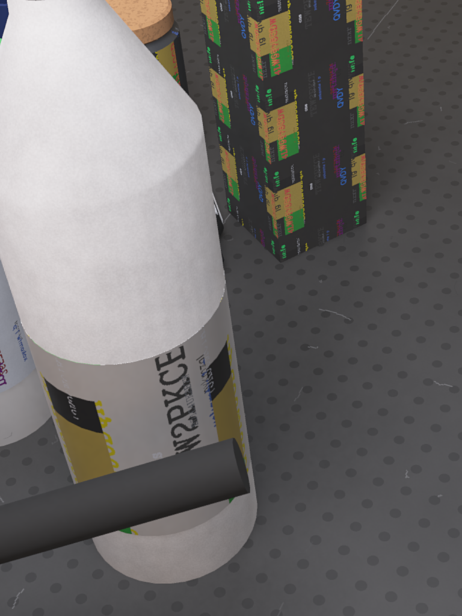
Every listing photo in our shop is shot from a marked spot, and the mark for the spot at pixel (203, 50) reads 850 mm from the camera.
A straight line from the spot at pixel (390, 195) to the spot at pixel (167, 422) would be 319 mm long.
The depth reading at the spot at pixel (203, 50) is 850 mm.
